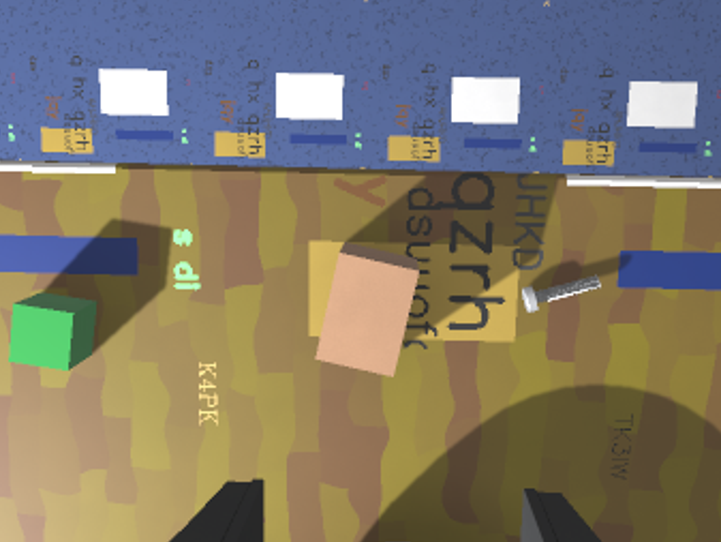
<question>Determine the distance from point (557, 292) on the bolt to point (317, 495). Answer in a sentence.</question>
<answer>In the real scene, point (557, 292) on the bolt and point (317, 495) are separated by 15 cm, point to point.</answer>
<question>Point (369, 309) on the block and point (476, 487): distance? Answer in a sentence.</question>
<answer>The Euclidean distance from point (369, 309) on the block to point (476, 487) measures 11.3 cm.</answer>
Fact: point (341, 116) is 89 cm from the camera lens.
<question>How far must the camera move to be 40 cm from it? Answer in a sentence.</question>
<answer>Going by the figure you gave, it's 49 cm.</answer>
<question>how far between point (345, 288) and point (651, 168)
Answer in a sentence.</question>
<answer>Going straight from point (345, 288) to point (651, 168) covers 71.2 cm.</answer>
